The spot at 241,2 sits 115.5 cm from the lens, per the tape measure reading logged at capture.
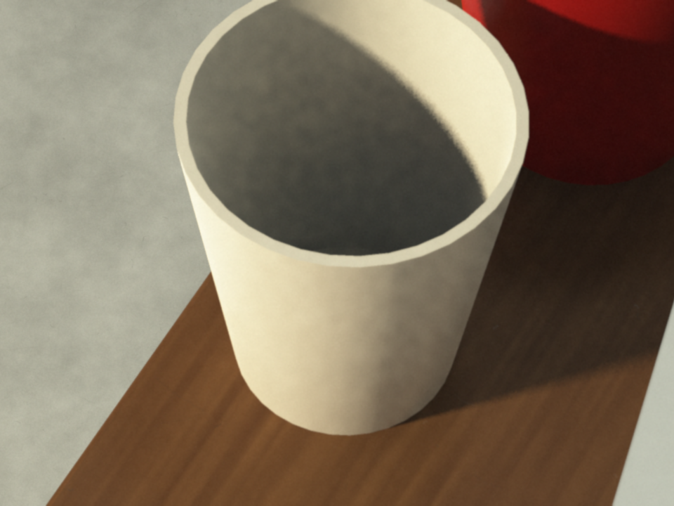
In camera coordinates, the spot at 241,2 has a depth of 115.5 cm.
